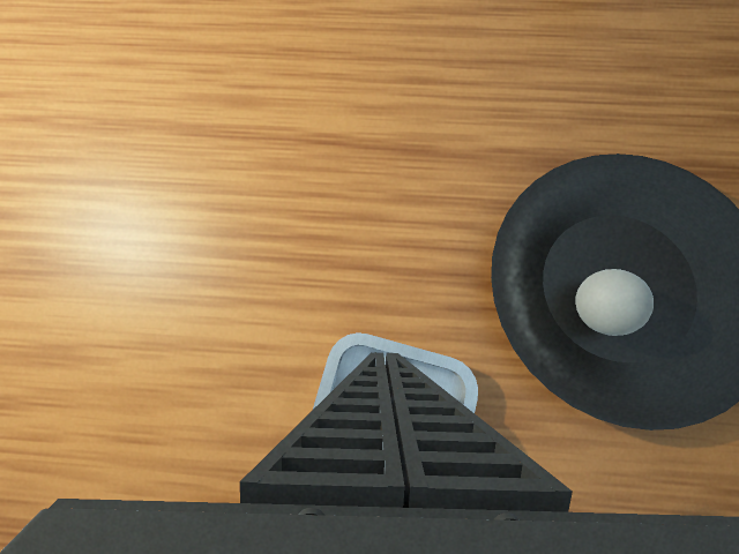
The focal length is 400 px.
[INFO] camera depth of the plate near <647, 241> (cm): 26.5
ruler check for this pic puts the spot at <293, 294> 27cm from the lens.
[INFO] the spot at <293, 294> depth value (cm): 27
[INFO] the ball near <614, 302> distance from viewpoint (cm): 22.1
